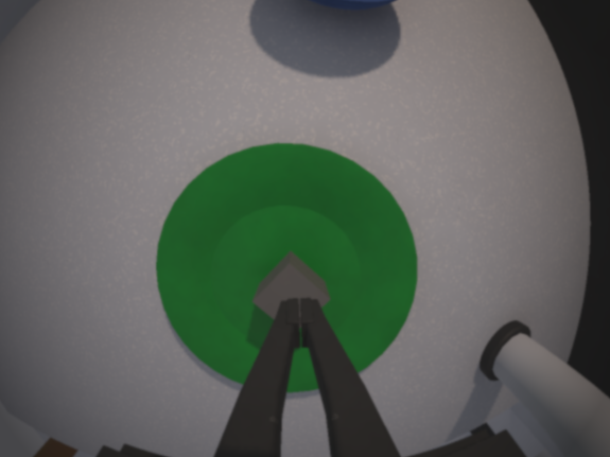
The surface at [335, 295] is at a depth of 0.229 m.
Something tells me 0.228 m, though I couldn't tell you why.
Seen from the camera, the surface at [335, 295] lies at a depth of 0.229 m.
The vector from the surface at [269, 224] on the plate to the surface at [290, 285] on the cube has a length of 0.061 m.
